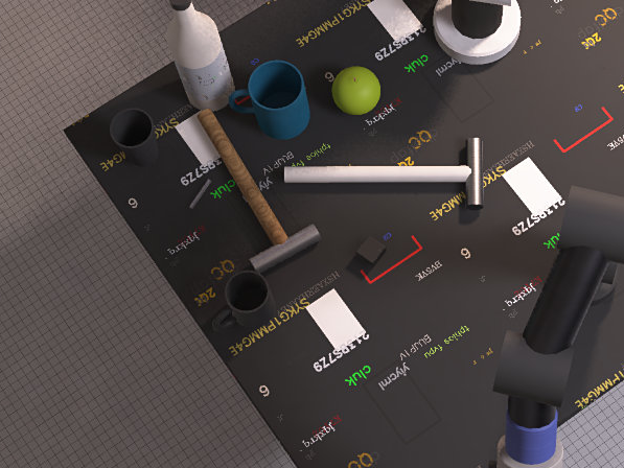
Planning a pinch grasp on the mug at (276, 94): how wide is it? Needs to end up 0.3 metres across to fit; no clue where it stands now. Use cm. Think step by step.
Depth ≈ 234.1 cm
Edges: (252, 75), (304, 128)
Size in the image = sqrt((304 - 252)^2 + (128 - 75)^2) = 74 px
Focal length ≈ 1520 px
Physical size = depth * size in the image / focal length = 234.1 * 74 / 1520 = 11.4 cm
